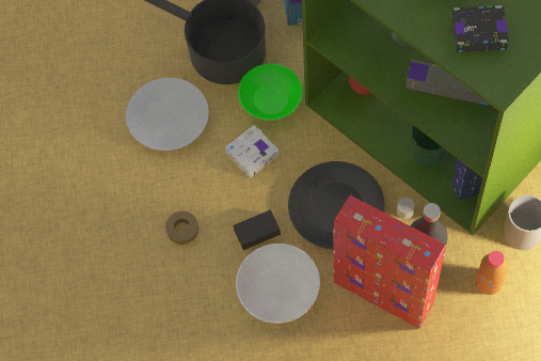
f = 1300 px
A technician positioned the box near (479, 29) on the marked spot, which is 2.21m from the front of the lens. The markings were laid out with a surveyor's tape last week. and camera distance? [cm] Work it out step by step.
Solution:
Distance from the camera = 221.0 cm (as stated)
There's nothing to calculate: the depth is 221.0 cm.
